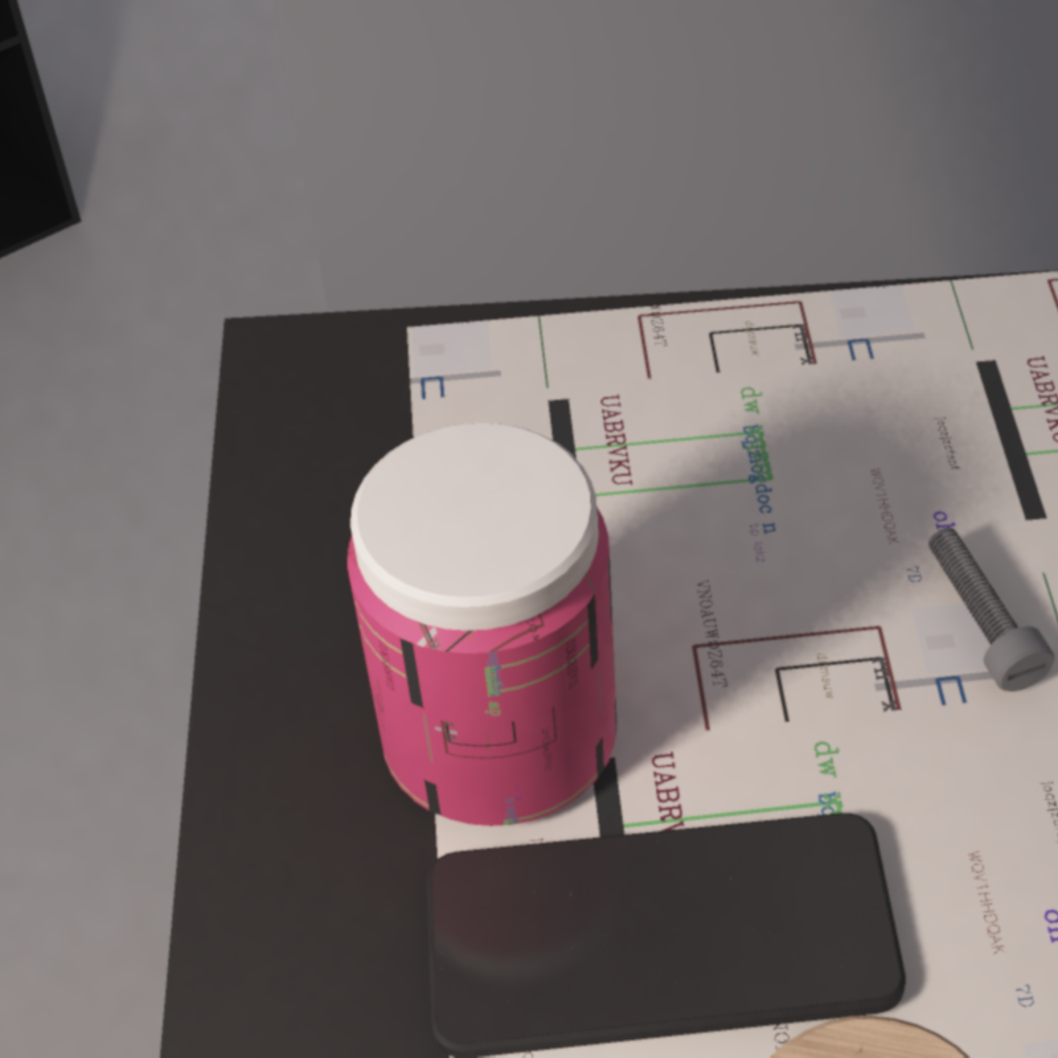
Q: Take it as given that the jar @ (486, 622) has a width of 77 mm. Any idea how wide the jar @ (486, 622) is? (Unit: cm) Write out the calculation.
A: Real size ≈ 7.7 cm, as given
So the width is 7.7 cm.
